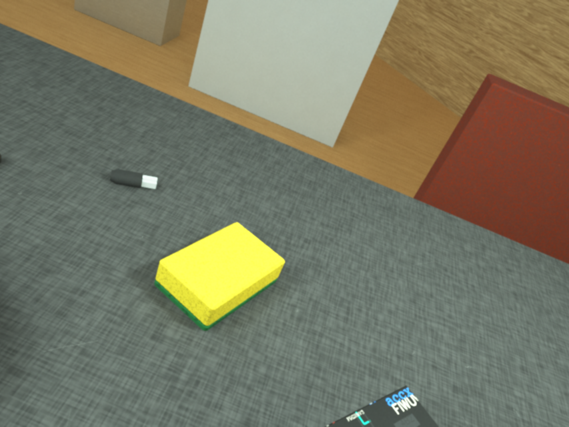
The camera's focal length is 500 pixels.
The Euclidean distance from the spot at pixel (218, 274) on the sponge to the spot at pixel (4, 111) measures 33 cm.
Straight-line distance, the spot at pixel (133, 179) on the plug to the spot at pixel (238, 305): 18 cm.
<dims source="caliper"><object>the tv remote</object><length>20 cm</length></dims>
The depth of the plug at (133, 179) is 51 cm.
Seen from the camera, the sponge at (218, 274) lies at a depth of 42 cm.
